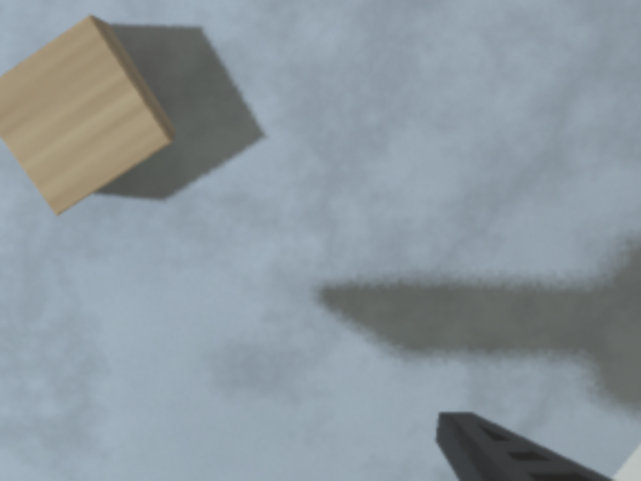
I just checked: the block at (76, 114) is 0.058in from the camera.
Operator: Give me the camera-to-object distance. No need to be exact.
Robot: It looks closer to 6in, so I'd double-check that 0.058in.
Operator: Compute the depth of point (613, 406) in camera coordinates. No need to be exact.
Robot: Approx. 9in
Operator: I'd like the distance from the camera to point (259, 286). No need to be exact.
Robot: Approx. 8in
